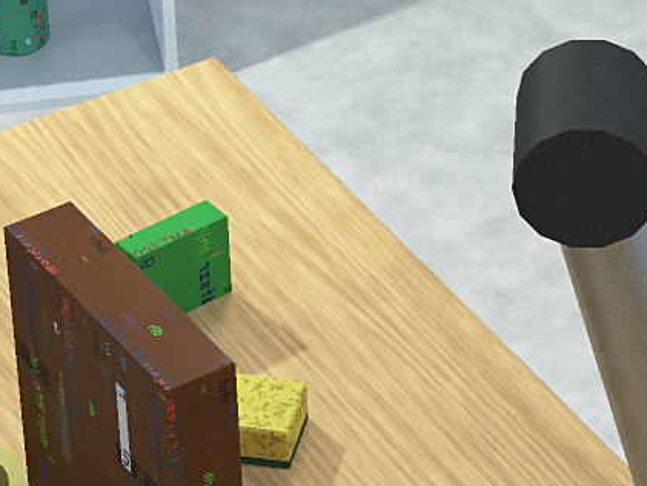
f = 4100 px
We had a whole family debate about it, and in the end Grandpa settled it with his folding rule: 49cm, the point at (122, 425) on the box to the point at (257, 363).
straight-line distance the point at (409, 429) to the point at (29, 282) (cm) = 47
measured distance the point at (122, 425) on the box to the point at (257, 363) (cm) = 49
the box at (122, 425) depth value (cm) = 309
